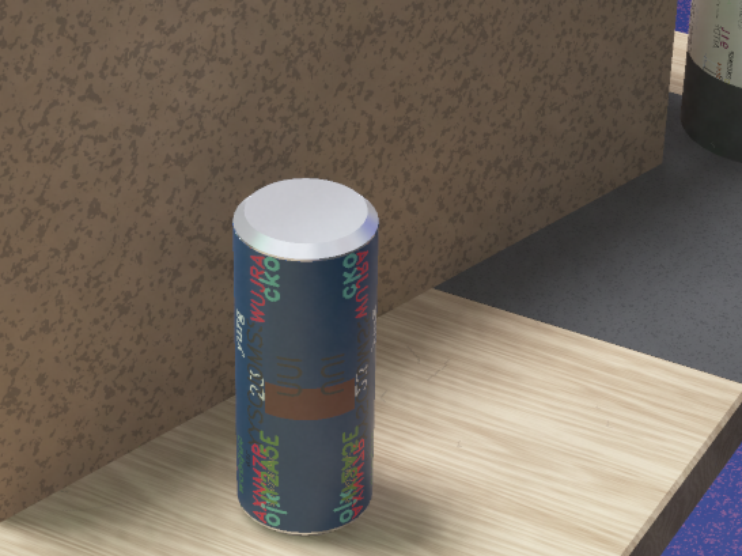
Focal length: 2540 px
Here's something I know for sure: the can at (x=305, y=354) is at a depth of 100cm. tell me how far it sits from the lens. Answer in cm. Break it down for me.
Distance ≈ 100.0 cm (from the question)
No estimate is needed, so the answer is 100.0 cm.
